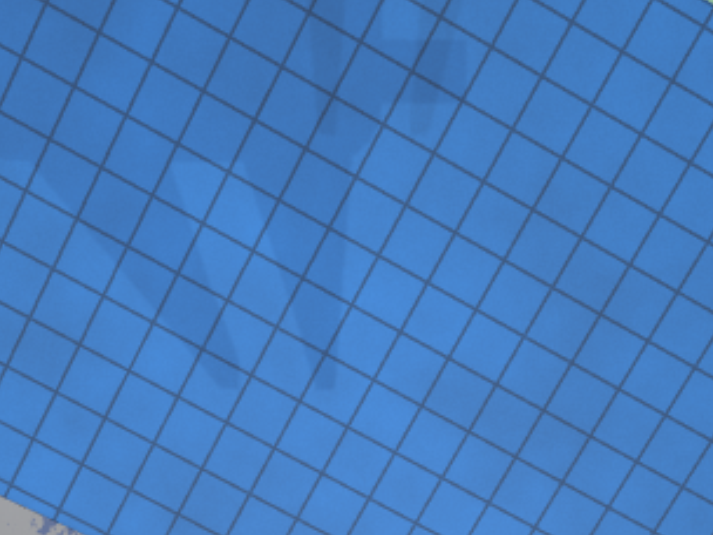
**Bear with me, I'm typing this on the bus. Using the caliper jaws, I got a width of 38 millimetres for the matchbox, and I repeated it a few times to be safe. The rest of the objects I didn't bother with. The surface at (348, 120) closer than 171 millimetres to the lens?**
no

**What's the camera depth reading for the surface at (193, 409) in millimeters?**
The surface at (193, 409) is at a depth of 204 millimetres.

